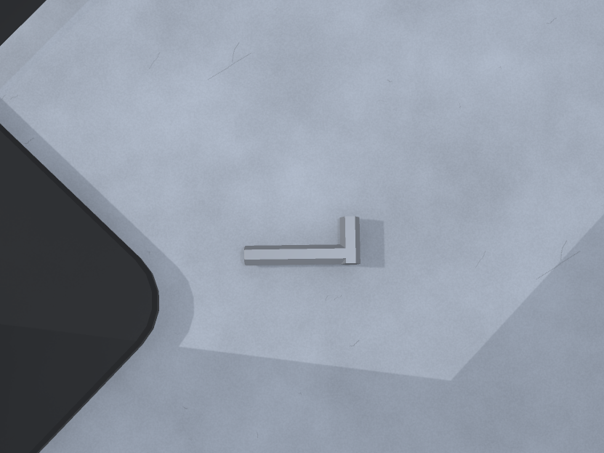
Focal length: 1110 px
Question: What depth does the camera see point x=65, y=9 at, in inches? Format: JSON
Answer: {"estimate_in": 19.1}

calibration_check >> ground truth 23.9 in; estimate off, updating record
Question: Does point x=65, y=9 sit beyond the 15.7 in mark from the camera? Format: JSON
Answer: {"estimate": true}

